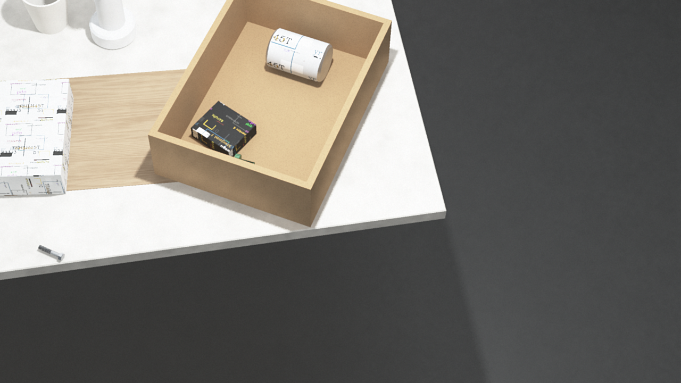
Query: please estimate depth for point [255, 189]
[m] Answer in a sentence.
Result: That's 2.17 metres.
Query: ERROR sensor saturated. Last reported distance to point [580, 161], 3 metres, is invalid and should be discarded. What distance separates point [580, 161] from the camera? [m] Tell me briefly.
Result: About 3.03 metres.
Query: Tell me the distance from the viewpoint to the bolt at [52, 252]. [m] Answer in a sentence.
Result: The bolt at [52, 252] sits about 2.15 metres away.
